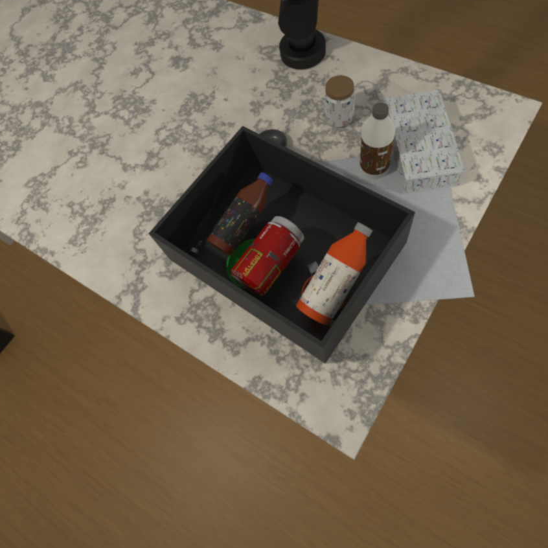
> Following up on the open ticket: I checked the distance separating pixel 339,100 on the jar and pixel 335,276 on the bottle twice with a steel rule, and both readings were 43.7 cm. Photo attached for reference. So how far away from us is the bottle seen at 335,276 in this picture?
The camera is 76.6 cm from the bottle seen at 335,276.
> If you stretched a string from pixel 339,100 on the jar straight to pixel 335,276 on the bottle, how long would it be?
43.7 cm
